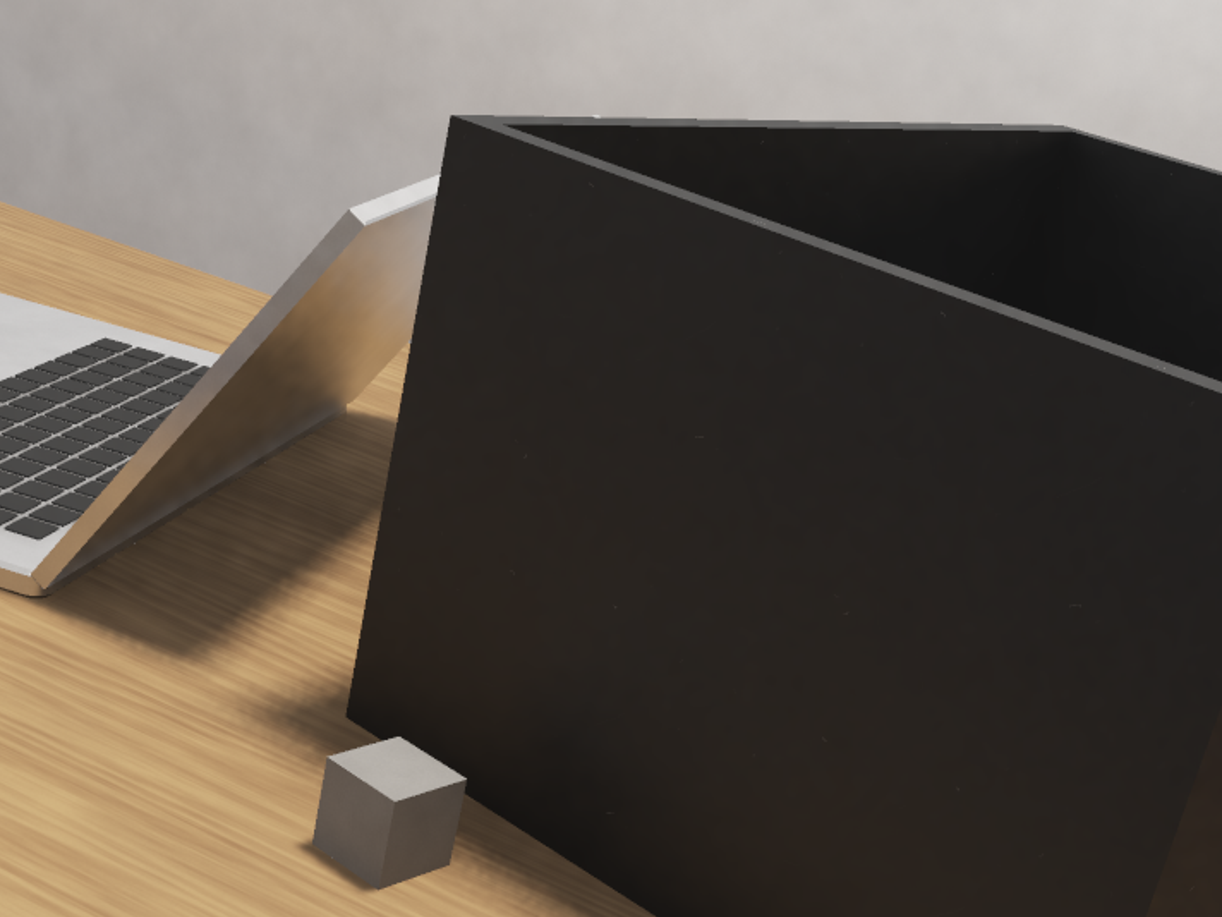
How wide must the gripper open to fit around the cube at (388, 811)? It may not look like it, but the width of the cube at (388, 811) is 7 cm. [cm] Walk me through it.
True size = 7.0 cm, as given
No estimate is needed, so the answer is 7.0 cm.
